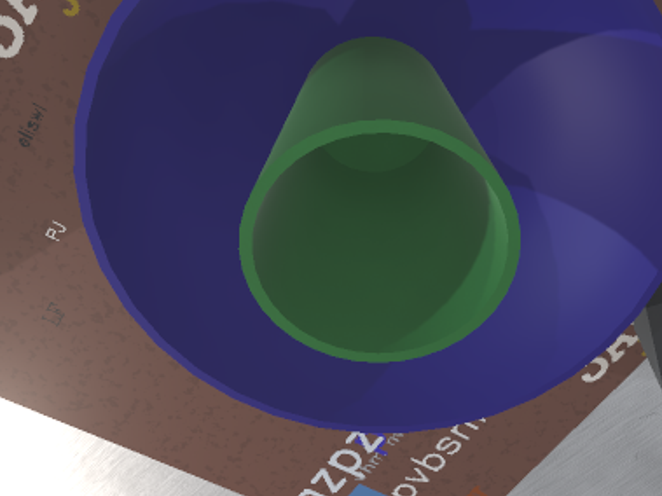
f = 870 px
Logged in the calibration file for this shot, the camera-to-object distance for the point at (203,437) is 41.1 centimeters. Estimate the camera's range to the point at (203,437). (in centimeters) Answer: 41.1 cm
